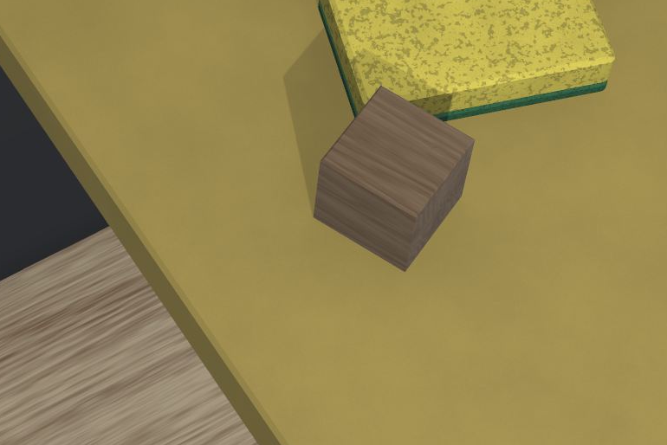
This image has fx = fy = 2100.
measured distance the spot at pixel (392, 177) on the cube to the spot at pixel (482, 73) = 3.1 inches
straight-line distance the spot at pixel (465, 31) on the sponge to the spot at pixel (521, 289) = 4.4 inches
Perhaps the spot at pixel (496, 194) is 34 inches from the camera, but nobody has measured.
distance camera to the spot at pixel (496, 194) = 33.8 inches
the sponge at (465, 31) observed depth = 34.2 inches
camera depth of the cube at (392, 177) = 31.8 inches
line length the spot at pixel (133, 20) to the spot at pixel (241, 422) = 26.9 inches
